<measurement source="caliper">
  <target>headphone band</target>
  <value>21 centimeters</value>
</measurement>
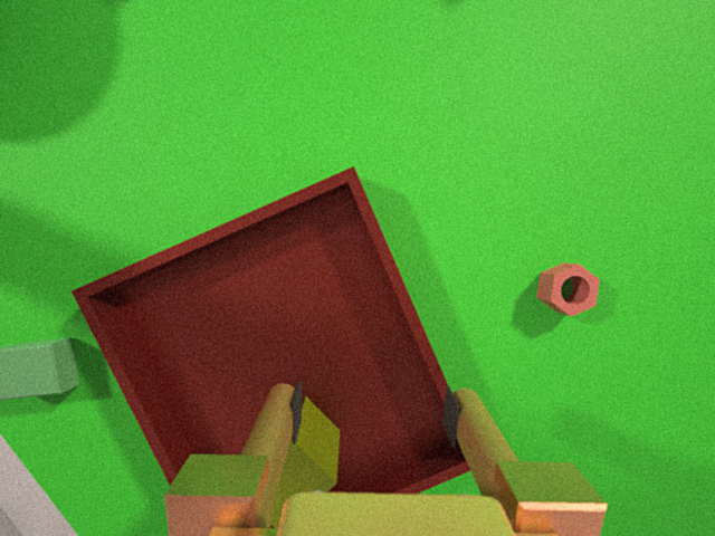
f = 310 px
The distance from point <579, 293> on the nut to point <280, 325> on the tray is 17.5 centimeters.
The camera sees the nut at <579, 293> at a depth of 18.2 centimeters.
